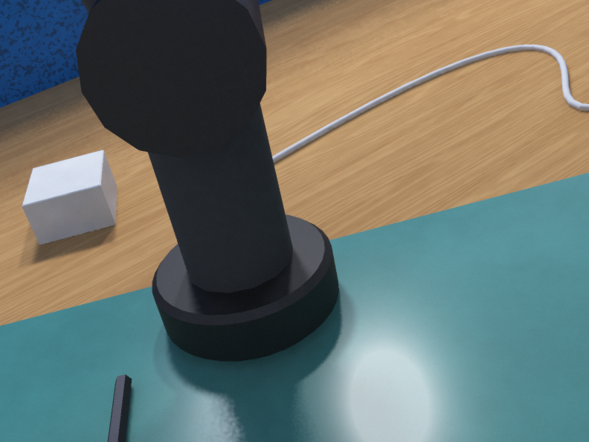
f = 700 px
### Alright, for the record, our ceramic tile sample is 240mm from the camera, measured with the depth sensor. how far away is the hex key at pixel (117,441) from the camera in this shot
approx. 353mm

